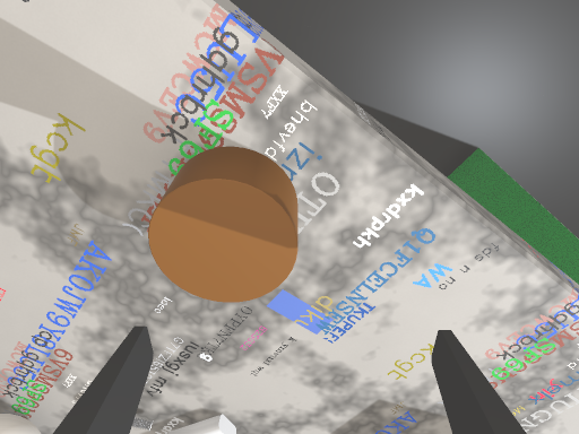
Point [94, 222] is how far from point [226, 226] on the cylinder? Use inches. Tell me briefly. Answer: Close to 2.8 inches.
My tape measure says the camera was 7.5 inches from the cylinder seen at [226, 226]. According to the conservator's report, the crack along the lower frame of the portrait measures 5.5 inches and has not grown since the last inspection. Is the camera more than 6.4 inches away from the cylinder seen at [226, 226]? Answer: Yes
